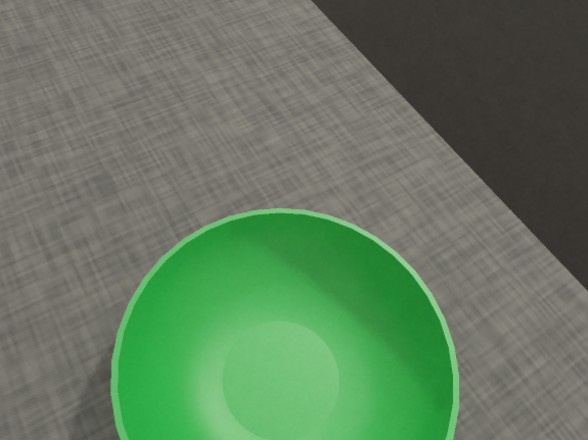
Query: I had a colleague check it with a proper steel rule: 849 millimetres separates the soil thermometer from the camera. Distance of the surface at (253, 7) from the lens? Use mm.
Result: Looks like 450 millimetres.
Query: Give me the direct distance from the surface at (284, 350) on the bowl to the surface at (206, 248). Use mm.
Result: It comes to 76 millimetres.
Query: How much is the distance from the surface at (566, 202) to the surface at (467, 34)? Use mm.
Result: Somewhere around 275 millimetres.
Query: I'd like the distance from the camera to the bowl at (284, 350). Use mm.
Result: About 284 millimetres.
